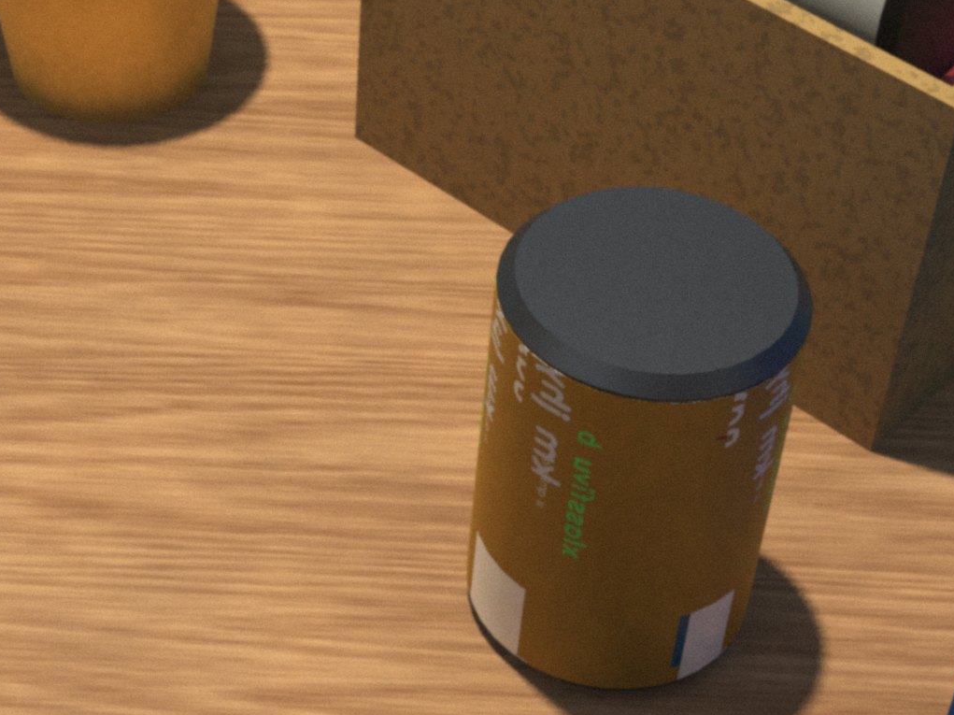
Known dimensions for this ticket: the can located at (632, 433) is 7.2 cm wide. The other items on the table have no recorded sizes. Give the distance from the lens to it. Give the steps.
Actual size ≈ 7.2 cm (your figure)
Endpoints: (482, 404), (776, 472)
Apparent size = sqrt((776 - 482)^2 + (472 - 404)^2) = 302 px
Focal length ≈ 2340 px
Depth = focal length * actual size / apparent size = 2340 * 7.2 / 302 = 55.8 cm
